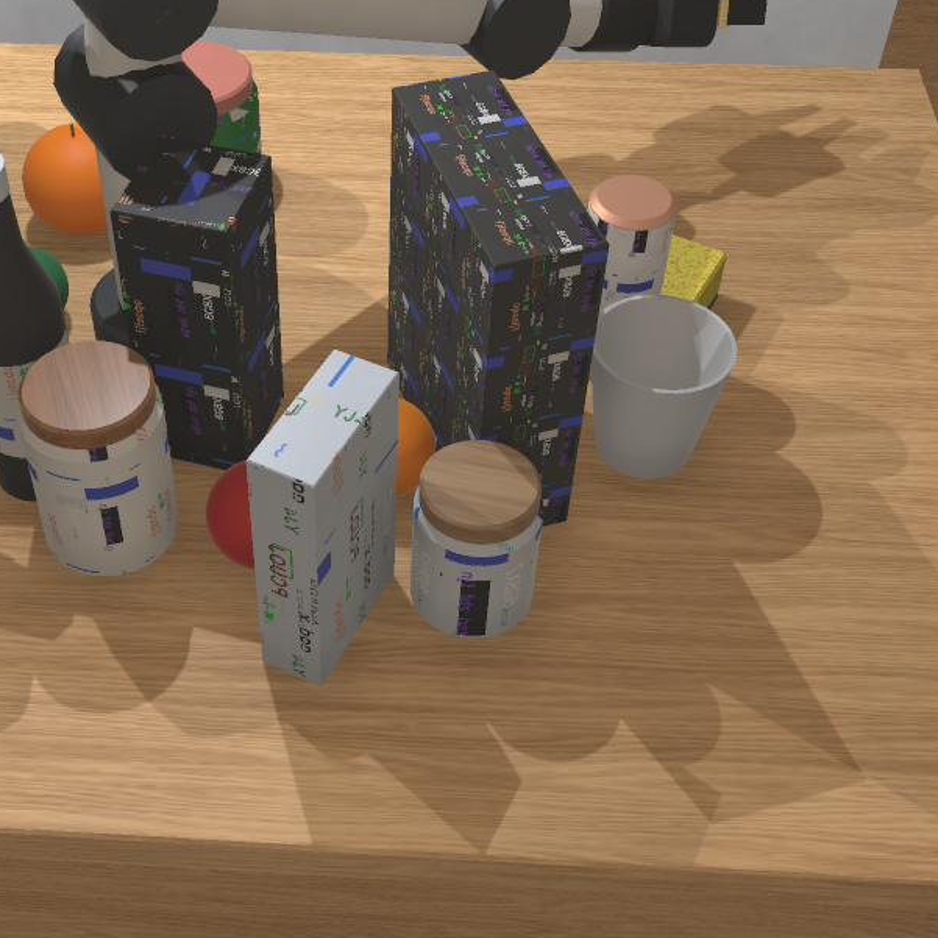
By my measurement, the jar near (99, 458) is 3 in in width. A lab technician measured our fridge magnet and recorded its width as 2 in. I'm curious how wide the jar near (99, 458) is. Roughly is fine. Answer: 3 in.
